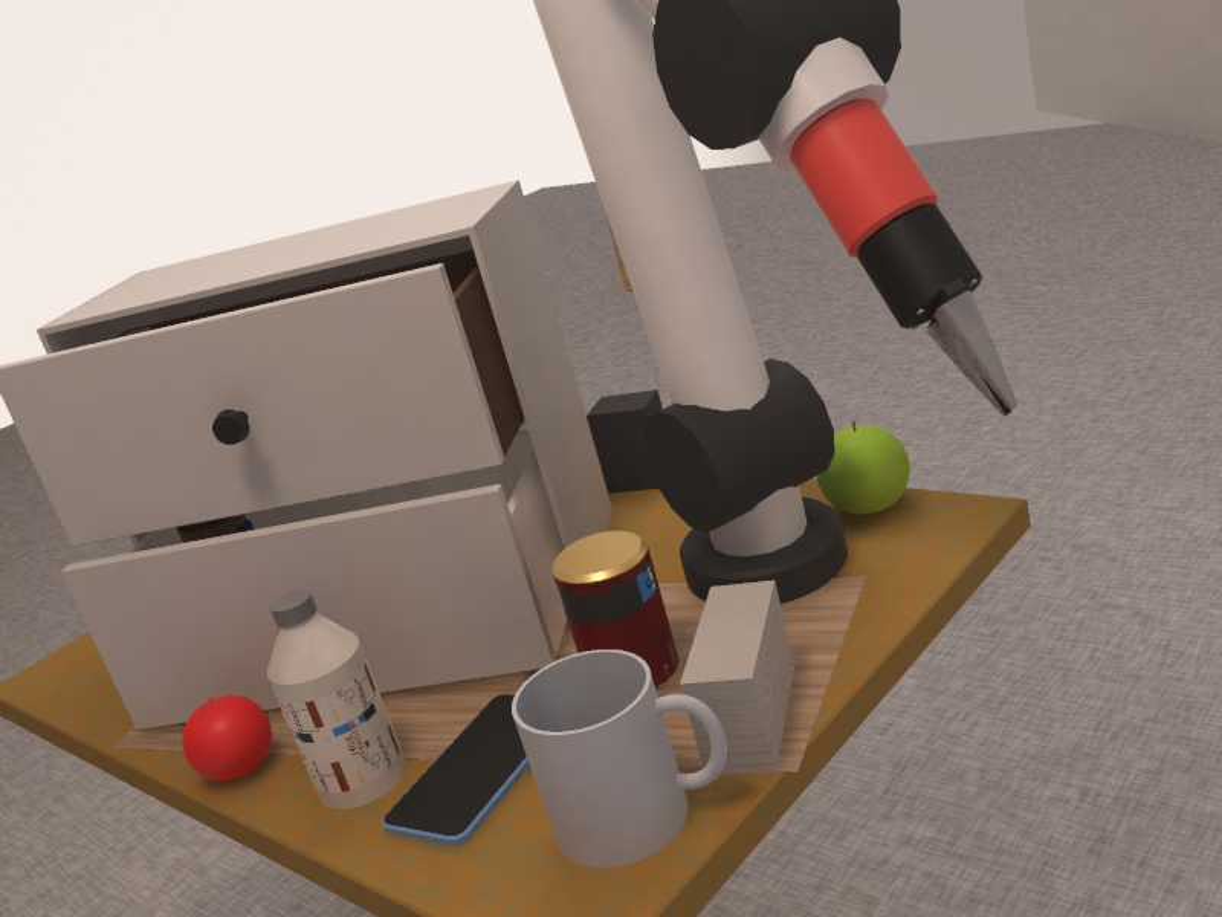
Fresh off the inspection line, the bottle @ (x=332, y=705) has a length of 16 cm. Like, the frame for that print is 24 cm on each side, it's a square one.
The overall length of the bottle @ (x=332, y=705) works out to 16 cm.
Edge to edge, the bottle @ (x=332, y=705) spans 6 cm.
